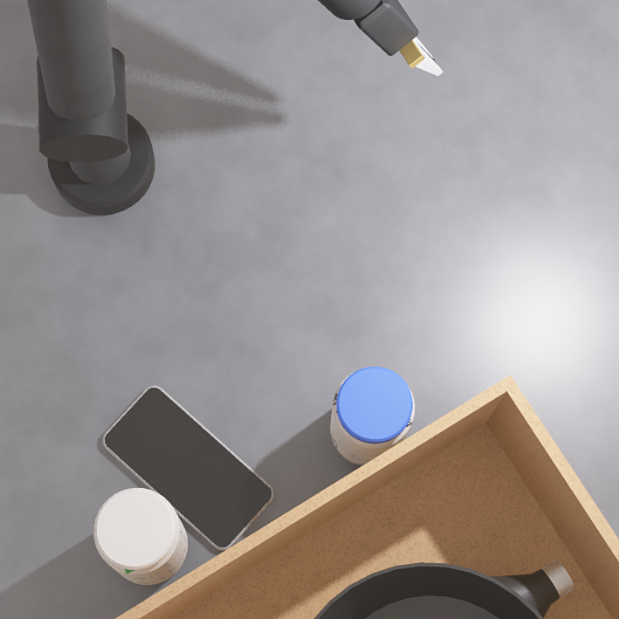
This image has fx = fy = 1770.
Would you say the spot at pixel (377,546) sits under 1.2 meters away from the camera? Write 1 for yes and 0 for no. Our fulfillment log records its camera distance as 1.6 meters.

0

